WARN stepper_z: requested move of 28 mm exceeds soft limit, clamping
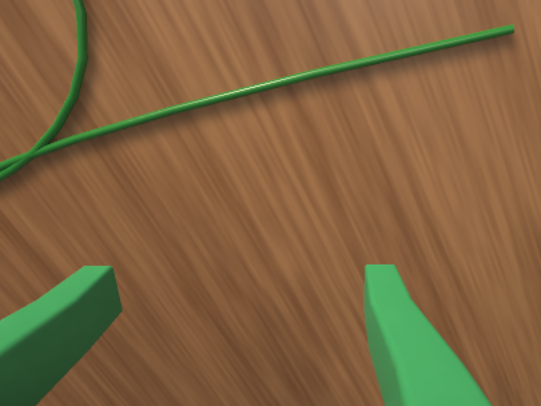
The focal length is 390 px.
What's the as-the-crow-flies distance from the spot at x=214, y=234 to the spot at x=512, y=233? 152 mm
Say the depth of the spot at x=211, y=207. 199 mm
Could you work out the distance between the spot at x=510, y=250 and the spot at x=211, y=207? 155 mm
